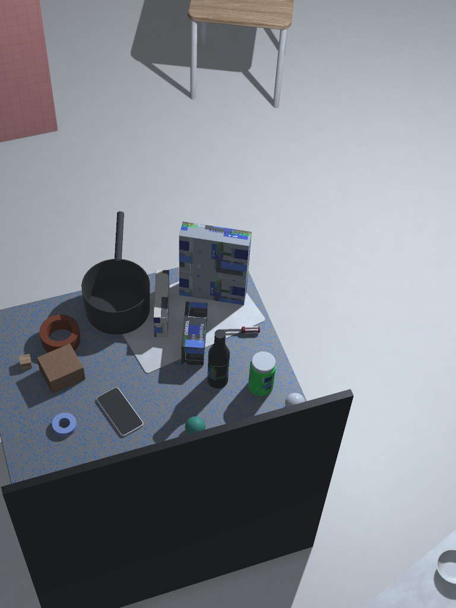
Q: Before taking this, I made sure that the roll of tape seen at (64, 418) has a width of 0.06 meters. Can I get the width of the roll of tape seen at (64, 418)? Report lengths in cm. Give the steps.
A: Real size = 6.0 cm (your figure)
Answer: 6.0 cm
